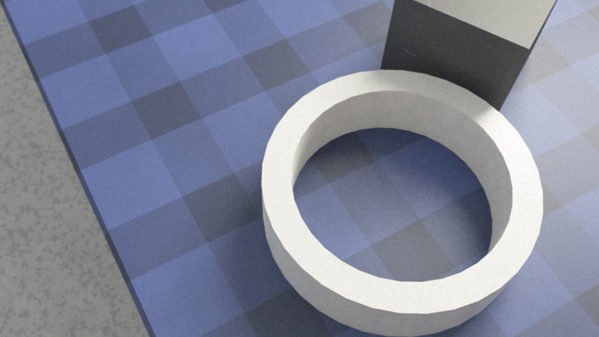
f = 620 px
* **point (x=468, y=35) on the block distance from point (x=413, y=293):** 9.3 cm
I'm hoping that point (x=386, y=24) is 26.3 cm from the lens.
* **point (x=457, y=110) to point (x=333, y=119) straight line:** 4.6 cm
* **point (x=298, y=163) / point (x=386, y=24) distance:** 9.2 cm
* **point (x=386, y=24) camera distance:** 28.5 cm
